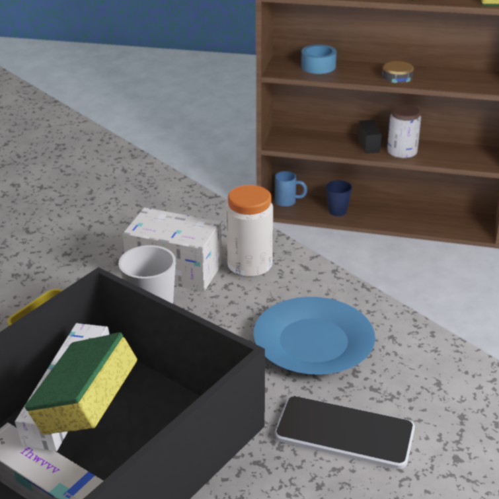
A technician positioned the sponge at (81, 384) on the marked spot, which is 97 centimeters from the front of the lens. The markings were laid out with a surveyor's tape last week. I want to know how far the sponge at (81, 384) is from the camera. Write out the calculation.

Distance from the camera = 97.0 cm (given)
Answer: 97.0 cm
